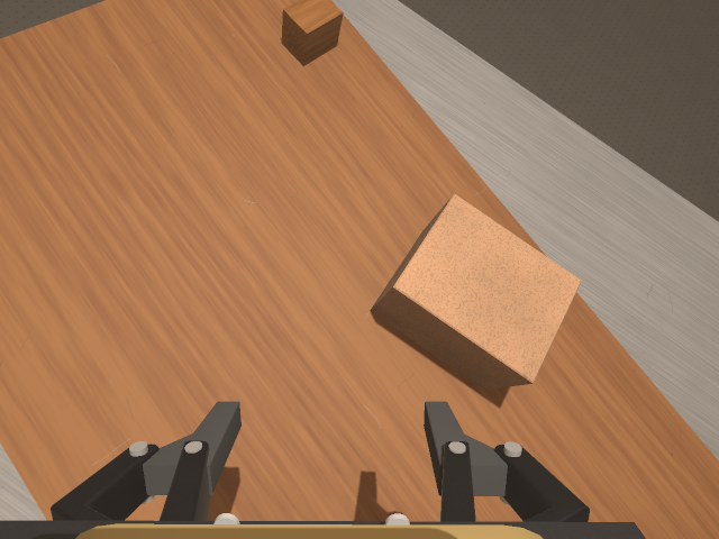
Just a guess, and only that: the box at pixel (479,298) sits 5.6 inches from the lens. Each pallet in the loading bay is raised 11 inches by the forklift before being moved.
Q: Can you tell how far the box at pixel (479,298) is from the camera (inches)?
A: 10.5
